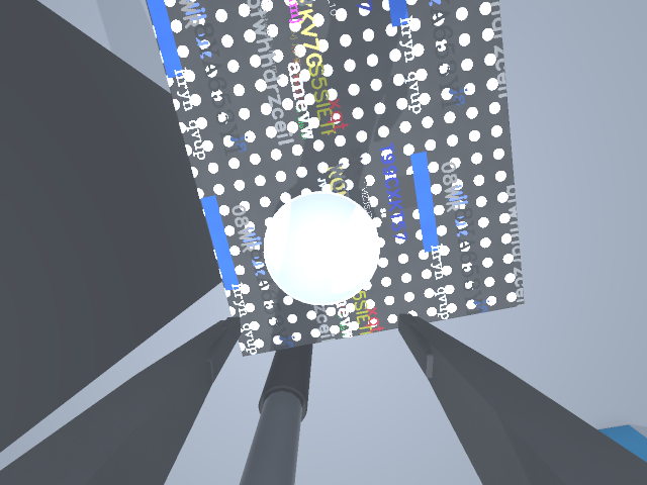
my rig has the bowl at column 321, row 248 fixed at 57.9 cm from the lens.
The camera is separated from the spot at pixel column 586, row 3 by 139.5 cm.
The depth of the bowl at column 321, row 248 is 57.9 cm.
